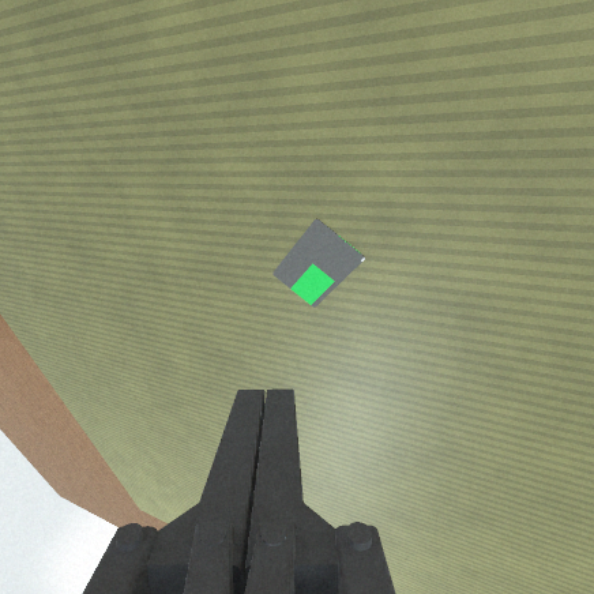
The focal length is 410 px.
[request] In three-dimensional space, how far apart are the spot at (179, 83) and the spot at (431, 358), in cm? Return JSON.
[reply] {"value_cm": 32}
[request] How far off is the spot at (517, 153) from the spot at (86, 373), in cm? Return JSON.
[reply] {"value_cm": 77}
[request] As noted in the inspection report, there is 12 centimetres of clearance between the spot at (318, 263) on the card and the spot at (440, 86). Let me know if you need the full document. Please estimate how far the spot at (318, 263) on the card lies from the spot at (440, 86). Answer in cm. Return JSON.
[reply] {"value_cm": 12}
